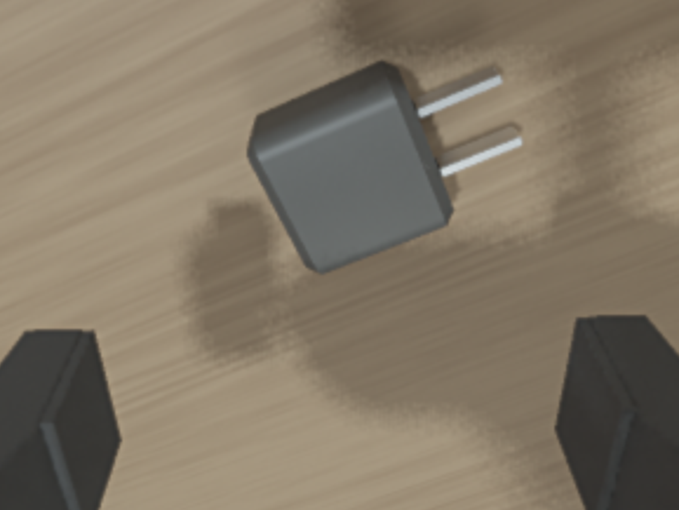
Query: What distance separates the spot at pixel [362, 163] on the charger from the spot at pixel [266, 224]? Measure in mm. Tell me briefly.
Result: Around 35 millimetres, point to point.
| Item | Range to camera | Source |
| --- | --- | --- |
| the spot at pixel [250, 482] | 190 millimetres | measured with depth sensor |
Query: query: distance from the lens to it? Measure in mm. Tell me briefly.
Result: No need to estimate: it's 190 millimetres.
